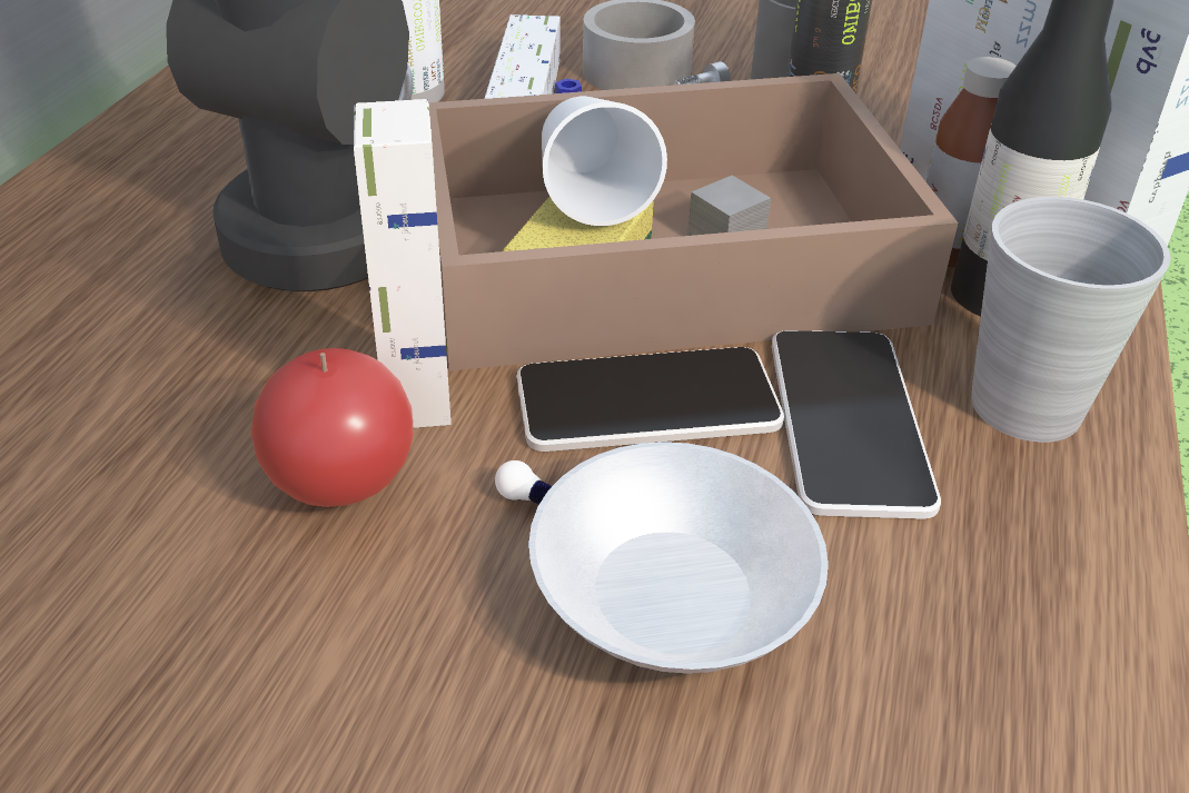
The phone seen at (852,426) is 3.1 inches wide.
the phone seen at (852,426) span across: 3.1 inches
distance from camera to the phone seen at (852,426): 27 inches
